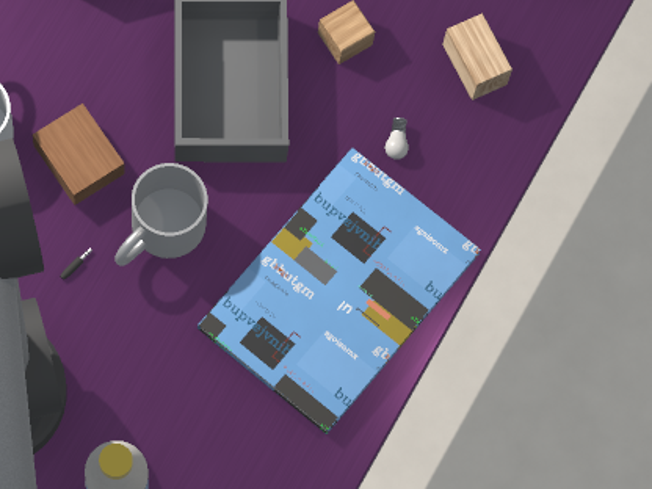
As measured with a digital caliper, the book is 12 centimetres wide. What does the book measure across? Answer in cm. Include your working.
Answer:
True span: about 12.0 cm (your figure)
So the width is 12.0 cm.
